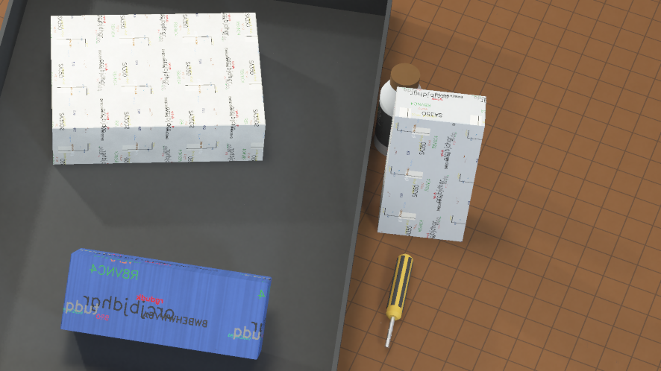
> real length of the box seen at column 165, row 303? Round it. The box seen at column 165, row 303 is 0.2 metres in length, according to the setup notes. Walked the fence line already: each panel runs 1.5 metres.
0.2 metres.
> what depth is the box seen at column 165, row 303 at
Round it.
2.4 metres.
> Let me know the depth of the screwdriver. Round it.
2.5 metres.
